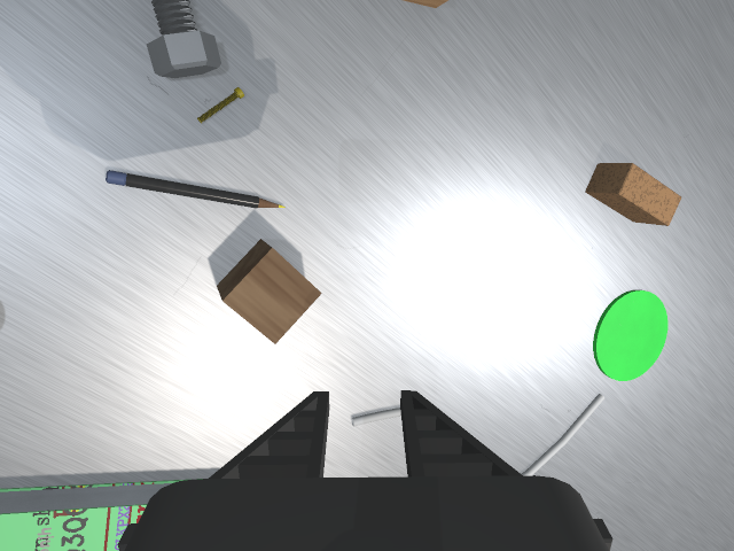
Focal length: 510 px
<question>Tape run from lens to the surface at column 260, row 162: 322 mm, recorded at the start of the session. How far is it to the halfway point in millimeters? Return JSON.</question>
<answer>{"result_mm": 161}</answer>
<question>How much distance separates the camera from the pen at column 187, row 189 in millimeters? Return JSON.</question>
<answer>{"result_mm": 303}</answer>
